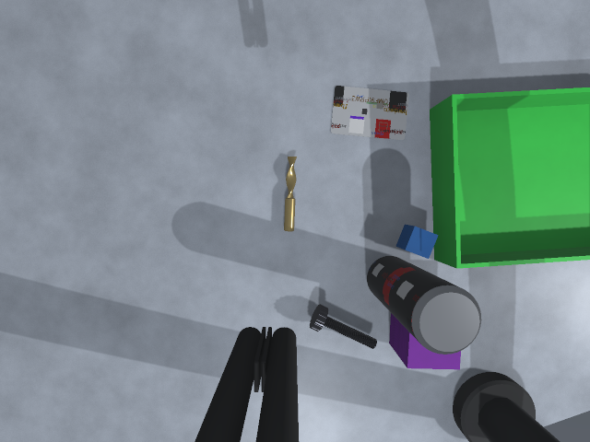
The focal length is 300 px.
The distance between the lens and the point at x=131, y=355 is 35cm.
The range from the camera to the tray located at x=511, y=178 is 34.7cm.
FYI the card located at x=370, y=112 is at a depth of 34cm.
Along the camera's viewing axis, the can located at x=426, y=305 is 21.8cm out.
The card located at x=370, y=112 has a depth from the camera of 34cm.
